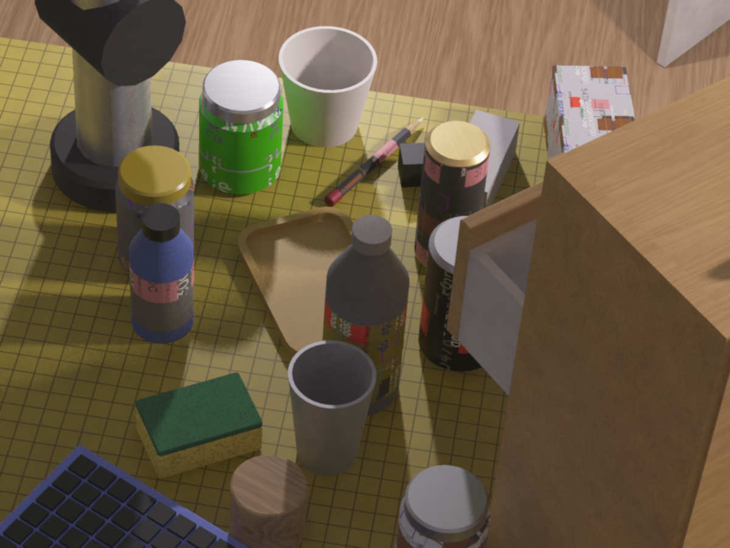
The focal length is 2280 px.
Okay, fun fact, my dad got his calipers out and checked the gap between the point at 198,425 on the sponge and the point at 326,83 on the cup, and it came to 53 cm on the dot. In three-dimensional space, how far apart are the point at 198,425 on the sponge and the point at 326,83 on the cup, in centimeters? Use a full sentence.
The 3D distance between the point at 198,425 on the sponge and the point at 326,83 on the cup comes to 53 cm.

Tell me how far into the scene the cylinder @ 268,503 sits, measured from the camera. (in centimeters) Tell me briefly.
The camera is separated from the cylinder @ 268,503 by 214 cm.

